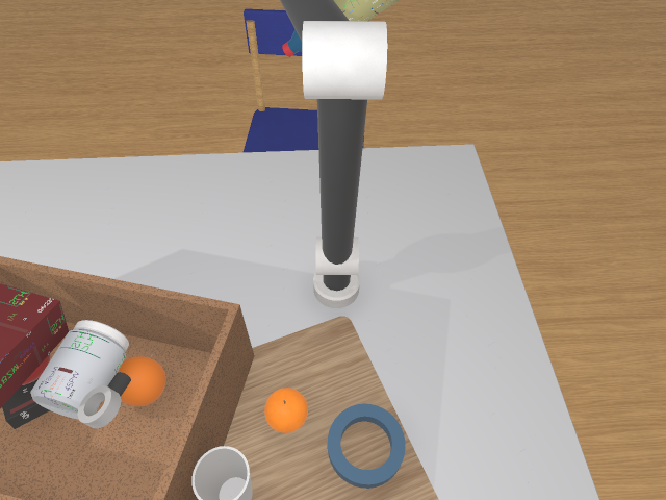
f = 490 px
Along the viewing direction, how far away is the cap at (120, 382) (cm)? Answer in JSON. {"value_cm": 68.7}
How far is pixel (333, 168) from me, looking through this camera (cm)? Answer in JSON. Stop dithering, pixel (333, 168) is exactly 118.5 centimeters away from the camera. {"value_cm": 118.5}
